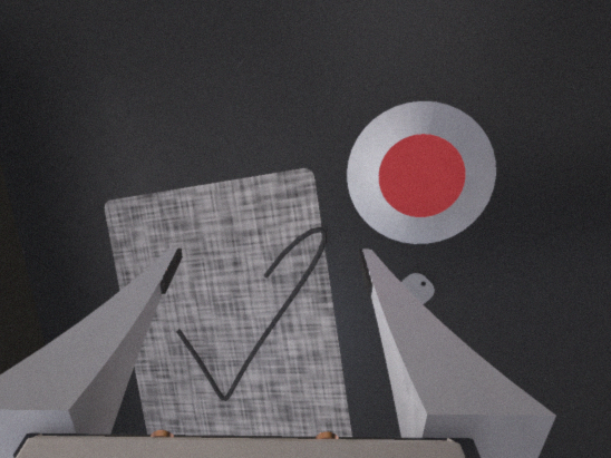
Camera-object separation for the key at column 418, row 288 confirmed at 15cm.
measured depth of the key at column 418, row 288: 15cm
